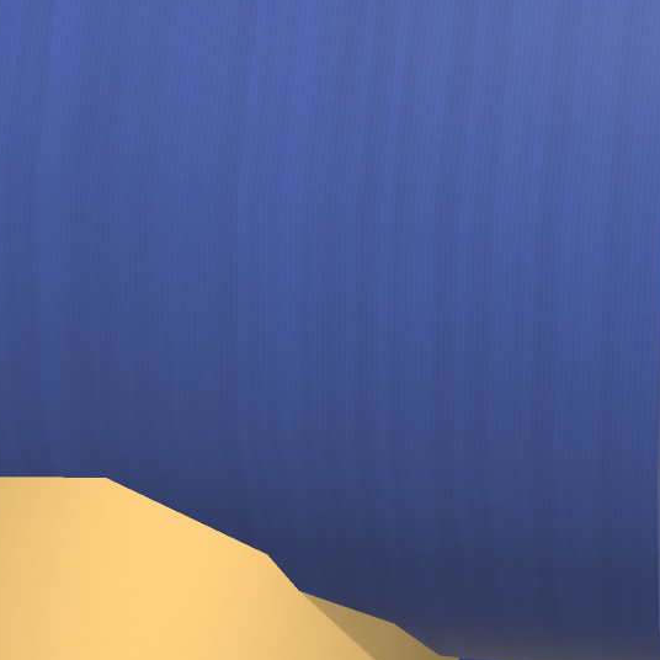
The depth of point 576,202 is 24.8 centimetres.
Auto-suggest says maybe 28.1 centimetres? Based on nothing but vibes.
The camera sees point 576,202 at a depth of 24.8 centimetres.
